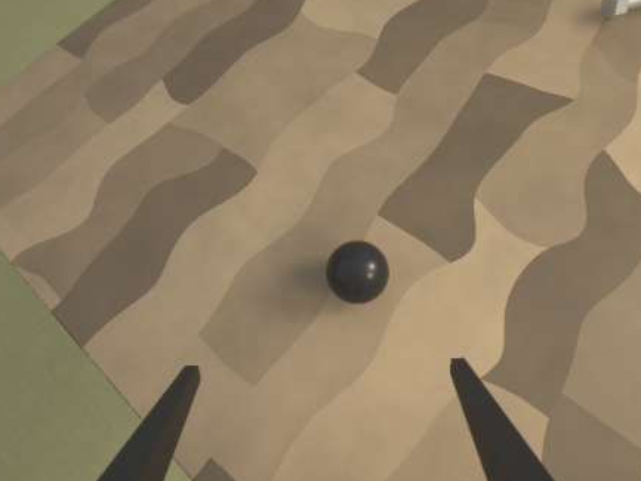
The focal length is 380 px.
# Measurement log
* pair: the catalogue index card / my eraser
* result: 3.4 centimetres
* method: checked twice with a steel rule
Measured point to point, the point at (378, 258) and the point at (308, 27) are 26.5 centimetres apart.
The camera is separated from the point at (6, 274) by 123.3 centimetres.
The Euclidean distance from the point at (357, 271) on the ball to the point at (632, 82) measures 26.8 centimetres.
